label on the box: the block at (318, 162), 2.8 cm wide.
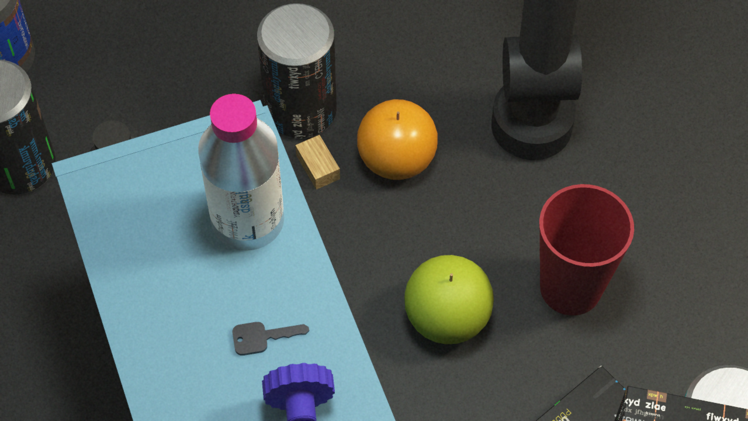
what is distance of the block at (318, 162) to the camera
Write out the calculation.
Actual size = 2.8 cm, as given
Opposite edges: (304, 169), (330, 154)
Size in pixels = sqrt((330 - 304)^2 + (169 - 154)^2) = 30 px
Focal length ≈ 1510 px
Depth = focal length * actual size / size in pixels = 1510 * 2.8 / 30 = 140.9 cm
